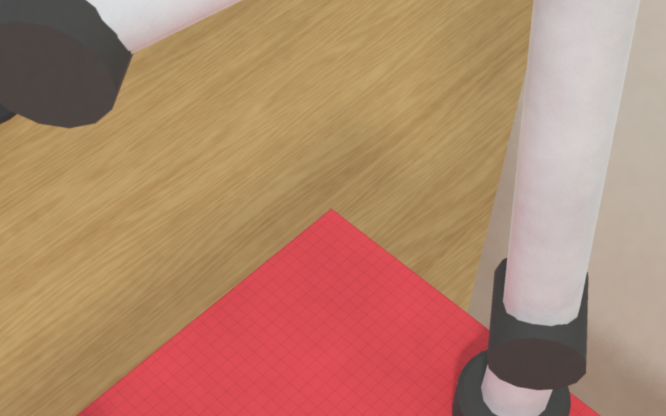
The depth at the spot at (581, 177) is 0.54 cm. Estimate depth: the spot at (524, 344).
0.644 m

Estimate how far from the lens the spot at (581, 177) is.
That 0.54 cm doesn't fit this picture. I'd estimate 0.544 m.

